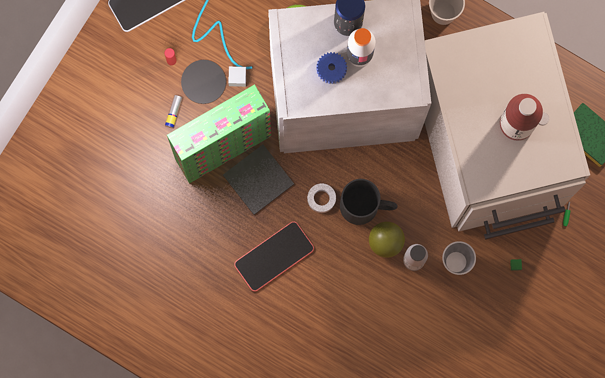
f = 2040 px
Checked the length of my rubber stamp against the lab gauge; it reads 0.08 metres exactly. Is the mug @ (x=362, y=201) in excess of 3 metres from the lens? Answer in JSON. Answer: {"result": true}
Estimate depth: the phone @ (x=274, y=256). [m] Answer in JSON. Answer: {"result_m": 4.07}
